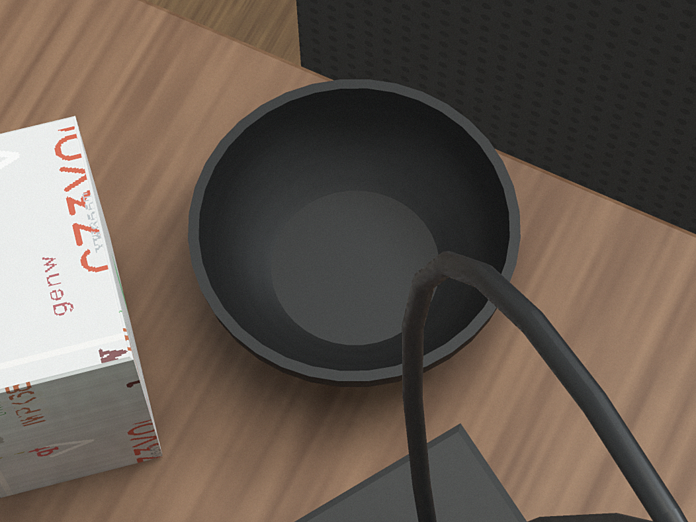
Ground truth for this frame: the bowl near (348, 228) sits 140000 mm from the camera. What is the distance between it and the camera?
That 140000 mm doesn't fit this picture. I'd estimate 615 mm.
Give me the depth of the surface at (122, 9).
About 650 mm
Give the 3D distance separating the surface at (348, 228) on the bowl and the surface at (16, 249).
About 117 mm
